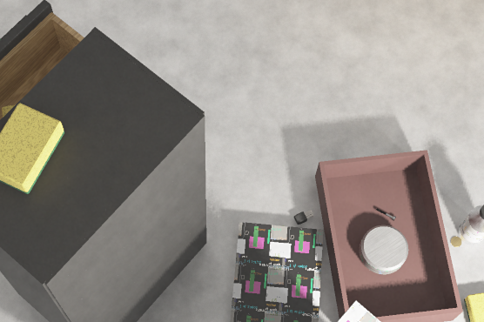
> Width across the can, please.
Approximately 8.7cm.
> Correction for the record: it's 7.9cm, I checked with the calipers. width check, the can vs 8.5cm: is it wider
No.
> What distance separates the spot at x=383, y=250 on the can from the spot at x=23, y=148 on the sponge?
Approximately 71.3cm.
